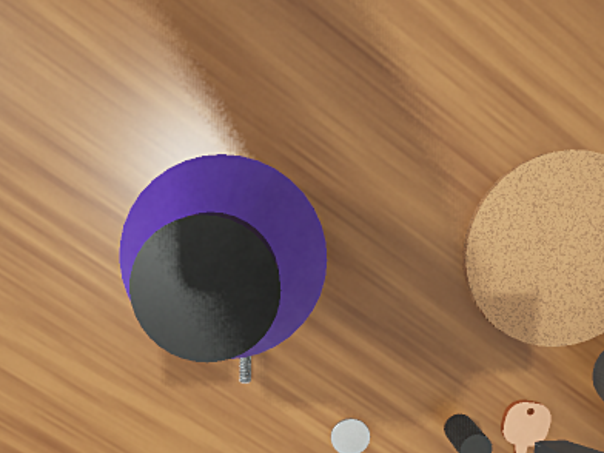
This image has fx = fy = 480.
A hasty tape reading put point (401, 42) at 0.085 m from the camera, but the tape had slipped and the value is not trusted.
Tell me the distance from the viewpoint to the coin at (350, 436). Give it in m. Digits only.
0.239
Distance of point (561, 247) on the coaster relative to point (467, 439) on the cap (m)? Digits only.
0.103
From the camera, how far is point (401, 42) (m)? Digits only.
0.229
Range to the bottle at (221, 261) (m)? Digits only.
0.094
